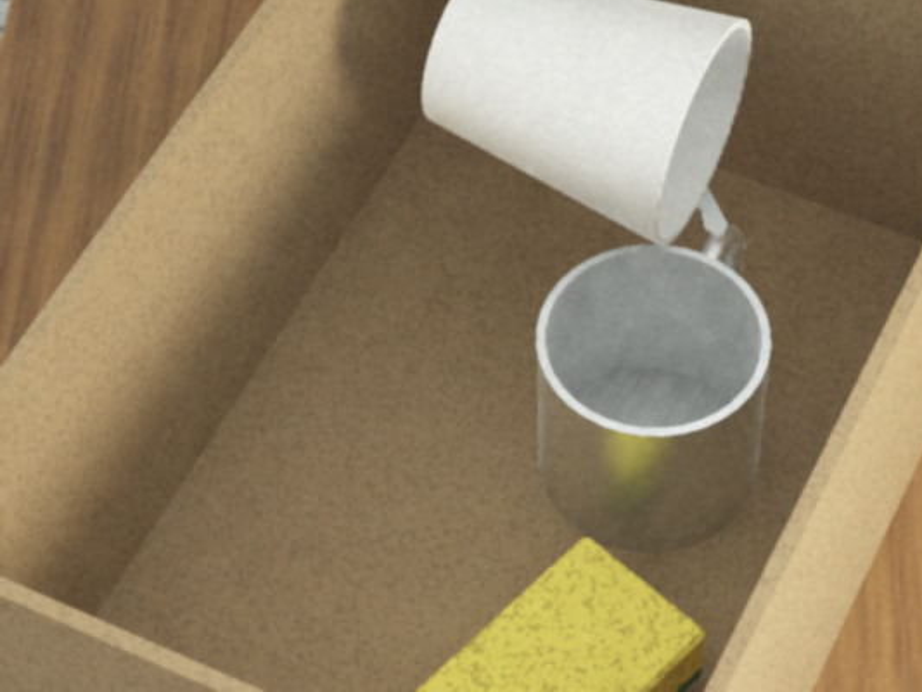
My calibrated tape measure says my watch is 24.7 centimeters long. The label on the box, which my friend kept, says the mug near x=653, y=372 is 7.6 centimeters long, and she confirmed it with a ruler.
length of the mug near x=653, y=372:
7.6 centimeters
